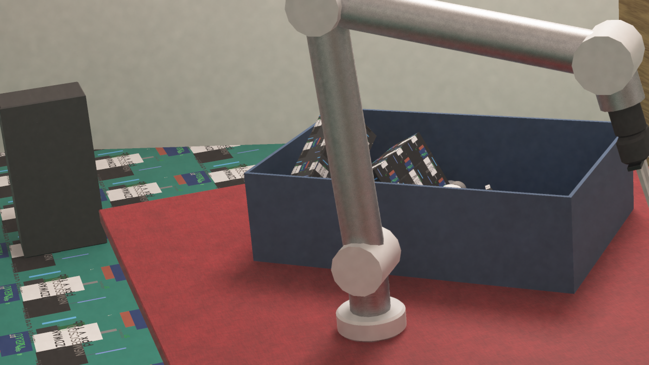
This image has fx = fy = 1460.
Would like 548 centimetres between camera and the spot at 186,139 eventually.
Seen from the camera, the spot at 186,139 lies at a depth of 575 centimetres.
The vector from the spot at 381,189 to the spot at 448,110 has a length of 306 centimetres.
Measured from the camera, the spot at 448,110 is 553 centimetres away.
